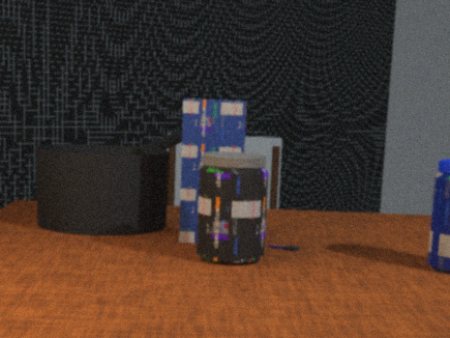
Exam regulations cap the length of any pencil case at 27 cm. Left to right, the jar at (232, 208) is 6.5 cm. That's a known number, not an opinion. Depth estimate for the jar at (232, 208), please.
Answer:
approx. 73.9 cm
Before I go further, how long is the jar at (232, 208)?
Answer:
approx. 10.4 cm
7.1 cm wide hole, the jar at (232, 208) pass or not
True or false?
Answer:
true
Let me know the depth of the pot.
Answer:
approx. 86.7 cm
